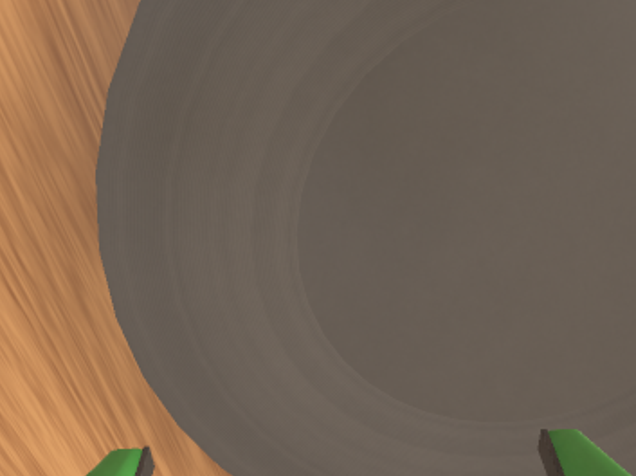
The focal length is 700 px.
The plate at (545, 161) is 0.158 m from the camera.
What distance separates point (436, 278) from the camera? 0.171 m.
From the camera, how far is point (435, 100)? 0.152 m.
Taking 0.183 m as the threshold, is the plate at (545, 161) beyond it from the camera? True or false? False.
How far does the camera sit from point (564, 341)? 0.179 m.
